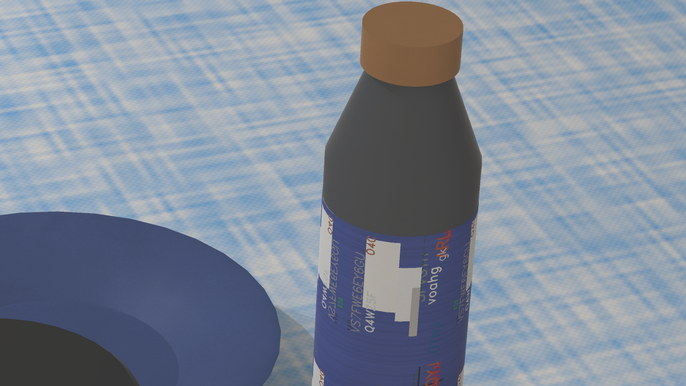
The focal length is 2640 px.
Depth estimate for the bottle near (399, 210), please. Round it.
About 0.78 meters.
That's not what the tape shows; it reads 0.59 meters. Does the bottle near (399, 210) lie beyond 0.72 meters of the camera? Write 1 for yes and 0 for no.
0
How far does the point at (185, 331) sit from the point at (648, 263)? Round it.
About 0.13 meters.
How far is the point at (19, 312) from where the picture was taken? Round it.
About 0.67 meters.
